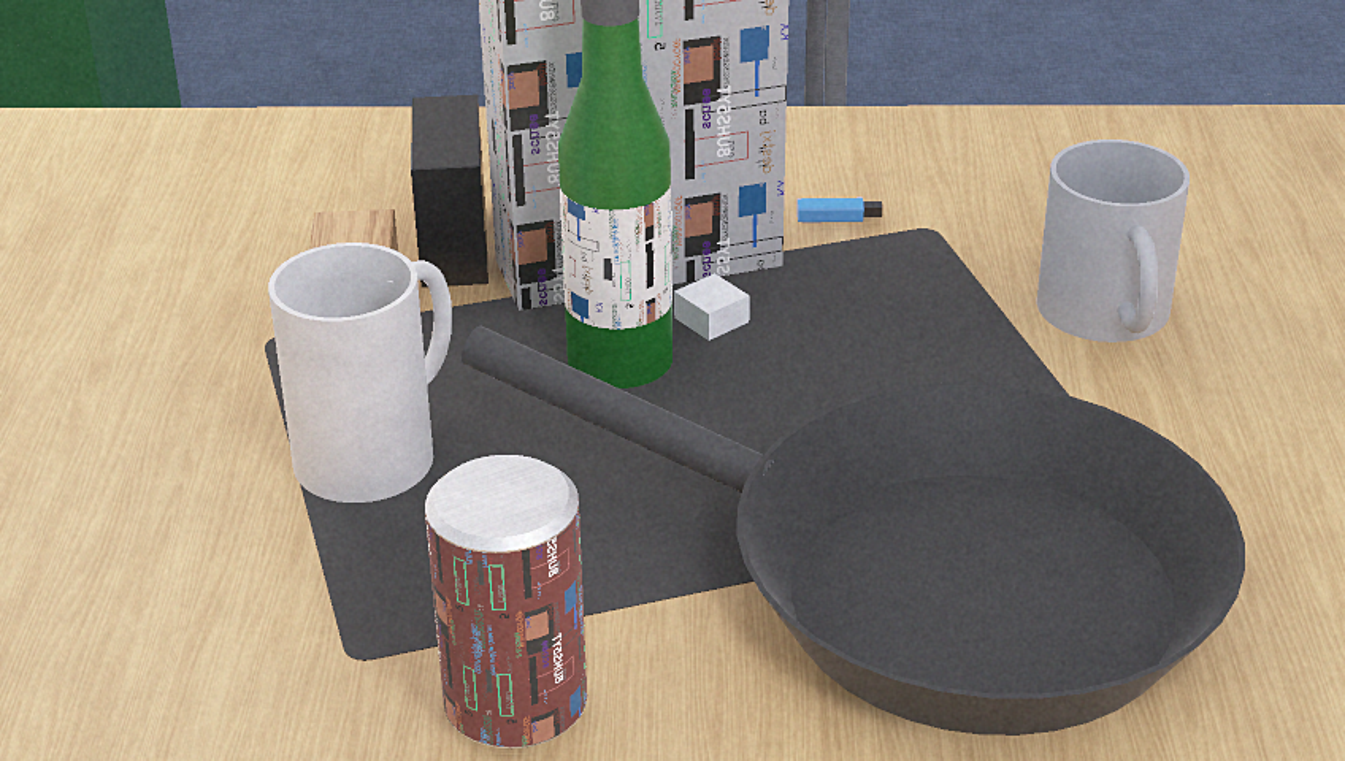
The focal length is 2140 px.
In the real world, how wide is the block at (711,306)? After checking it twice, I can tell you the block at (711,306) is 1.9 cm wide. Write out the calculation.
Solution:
Physical size = 1.9 cm (as stated)
There's nothing to calculate: the width is 1.9 cm.
